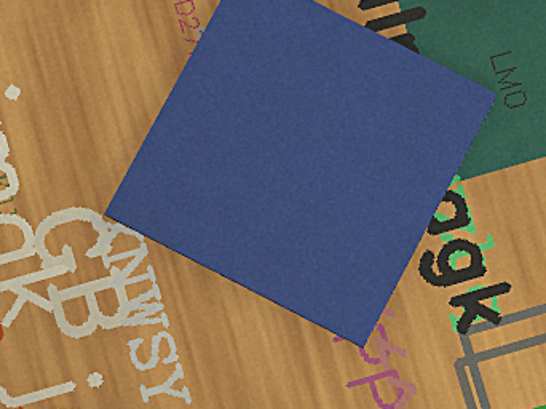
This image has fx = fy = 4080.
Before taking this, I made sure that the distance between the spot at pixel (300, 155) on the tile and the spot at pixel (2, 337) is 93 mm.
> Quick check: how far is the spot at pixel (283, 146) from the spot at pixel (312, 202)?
17 mm
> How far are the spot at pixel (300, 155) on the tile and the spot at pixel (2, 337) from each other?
93 mm
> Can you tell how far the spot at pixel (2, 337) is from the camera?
1081 mm
